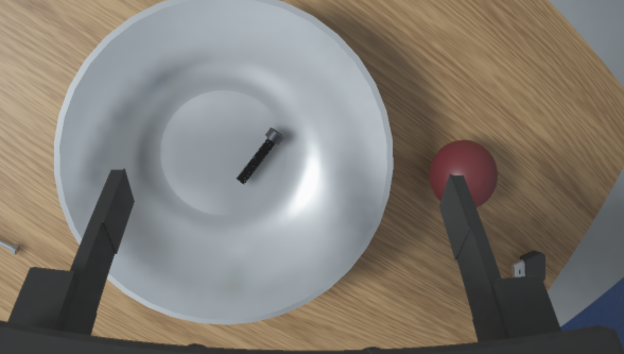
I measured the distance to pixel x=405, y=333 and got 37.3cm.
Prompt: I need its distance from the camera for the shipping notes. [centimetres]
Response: It's 37.3cm, as stated.

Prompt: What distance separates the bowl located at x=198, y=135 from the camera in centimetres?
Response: The depth is 29.7cm.

